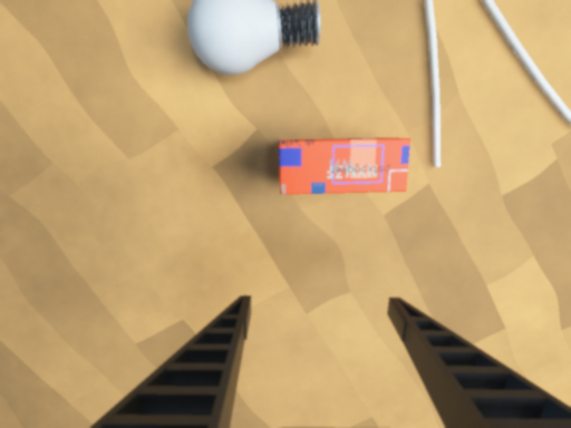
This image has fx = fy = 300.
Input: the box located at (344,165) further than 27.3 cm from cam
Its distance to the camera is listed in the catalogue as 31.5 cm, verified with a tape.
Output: Yes
